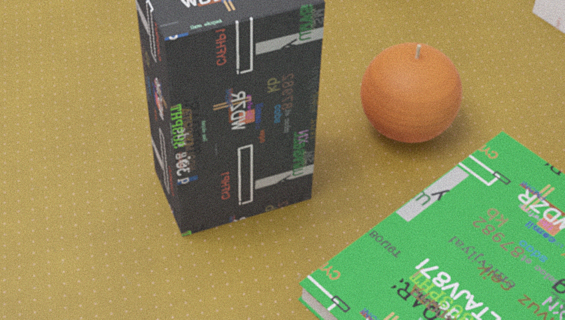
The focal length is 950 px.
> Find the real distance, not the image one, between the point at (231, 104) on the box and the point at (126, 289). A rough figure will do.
Approximately 13 centimeters
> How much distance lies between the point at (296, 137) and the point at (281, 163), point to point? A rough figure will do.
Approximately 2 centimeters
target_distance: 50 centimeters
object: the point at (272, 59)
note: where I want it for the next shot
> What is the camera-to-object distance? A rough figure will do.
Approximately 51 centimeters
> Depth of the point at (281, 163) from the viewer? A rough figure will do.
Approximately 57 centimeters
